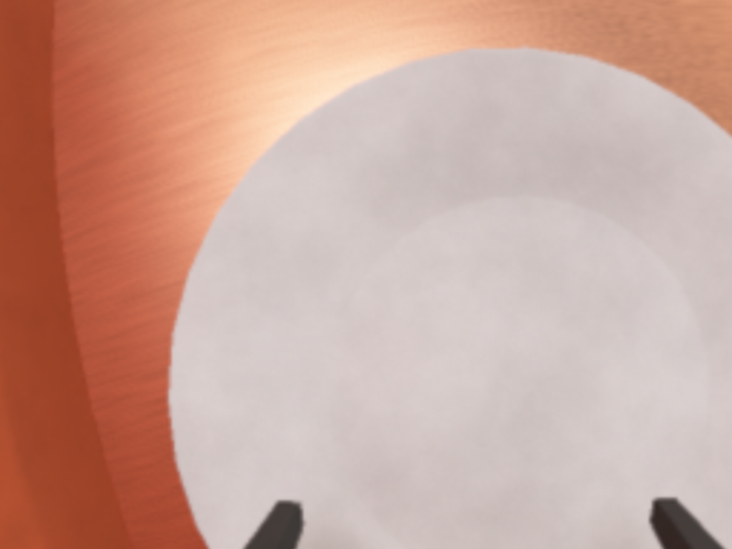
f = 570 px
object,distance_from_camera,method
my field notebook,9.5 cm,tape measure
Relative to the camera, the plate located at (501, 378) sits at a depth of 19.7 cm.
